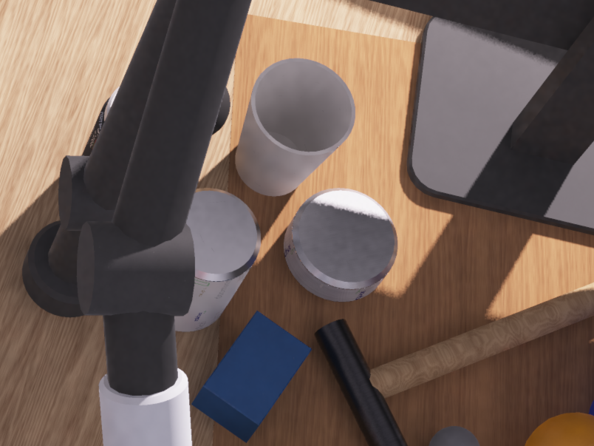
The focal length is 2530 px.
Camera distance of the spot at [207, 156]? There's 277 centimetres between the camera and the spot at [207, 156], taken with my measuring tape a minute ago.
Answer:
I'll go with the given 277 centimetres.
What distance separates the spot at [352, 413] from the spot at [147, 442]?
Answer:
It comes to 71 centimetres.
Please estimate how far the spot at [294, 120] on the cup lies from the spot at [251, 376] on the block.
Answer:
Straight line: 32 centimetres.
